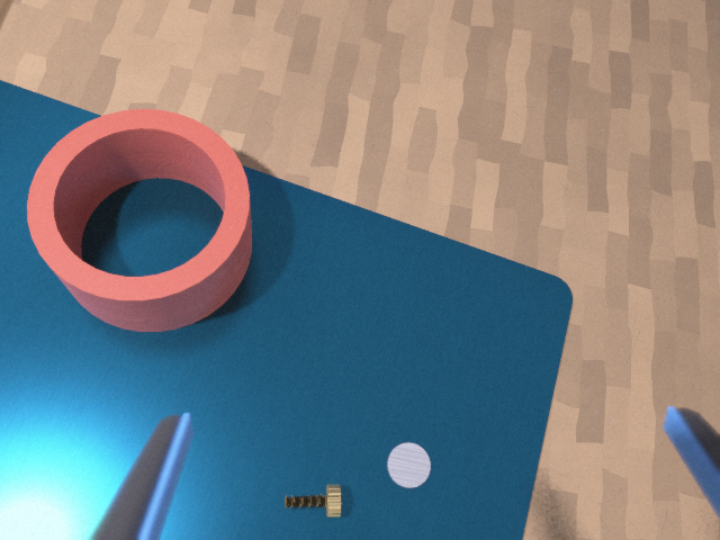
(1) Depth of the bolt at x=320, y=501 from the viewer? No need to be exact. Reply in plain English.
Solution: Roughly 31 centimetres.
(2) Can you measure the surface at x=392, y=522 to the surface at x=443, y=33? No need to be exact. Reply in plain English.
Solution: About 29 centimetres.
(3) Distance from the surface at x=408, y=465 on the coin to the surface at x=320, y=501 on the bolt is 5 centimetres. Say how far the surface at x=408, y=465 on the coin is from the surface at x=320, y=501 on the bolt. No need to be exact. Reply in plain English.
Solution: Straight line: 5 centimetres.
